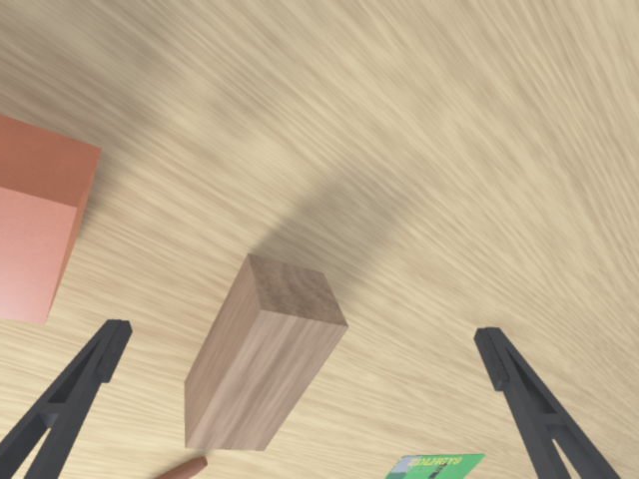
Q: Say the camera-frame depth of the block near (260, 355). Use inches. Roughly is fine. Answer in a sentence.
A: The depth of the block near (260, 355) is 6 inches.
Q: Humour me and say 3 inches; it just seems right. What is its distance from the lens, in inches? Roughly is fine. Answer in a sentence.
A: Measured from the camera, the block near (260, 355) is 6 inches away.
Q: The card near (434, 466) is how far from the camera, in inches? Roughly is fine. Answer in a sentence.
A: Along the camera's viewing axis, the card near (434, 466) is 13 inches out.
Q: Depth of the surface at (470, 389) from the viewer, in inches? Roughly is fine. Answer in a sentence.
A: The surface at (470, 389) sits 11 inches from the camera.
